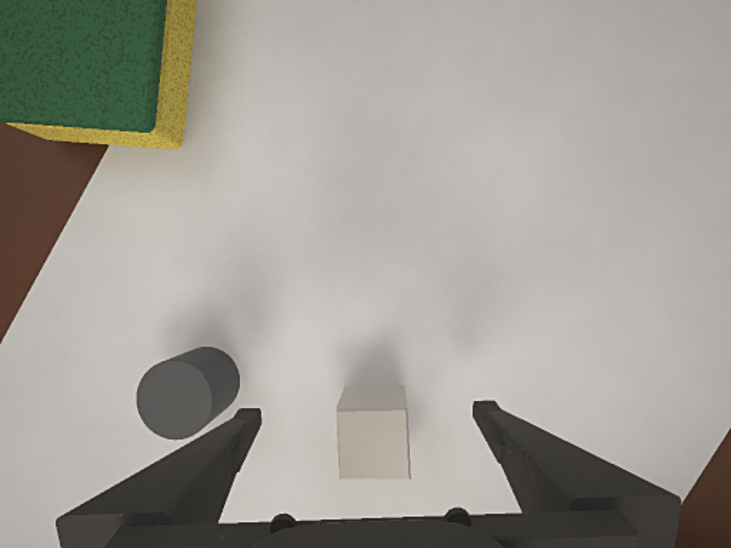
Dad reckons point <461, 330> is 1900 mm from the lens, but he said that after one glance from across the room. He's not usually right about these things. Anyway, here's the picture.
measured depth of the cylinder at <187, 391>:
138 mm
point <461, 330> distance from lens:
156 mm
